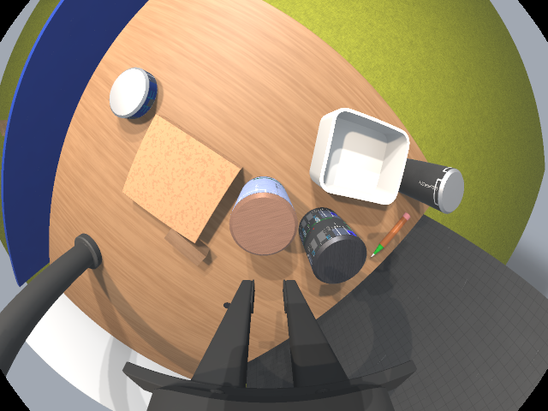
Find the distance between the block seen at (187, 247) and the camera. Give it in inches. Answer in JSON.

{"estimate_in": 11.8}

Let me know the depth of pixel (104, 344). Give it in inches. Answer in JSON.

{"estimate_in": 15.1}

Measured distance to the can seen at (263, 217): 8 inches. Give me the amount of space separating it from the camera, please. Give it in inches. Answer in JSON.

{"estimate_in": 8}

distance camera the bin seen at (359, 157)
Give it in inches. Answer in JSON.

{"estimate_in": 11.6}

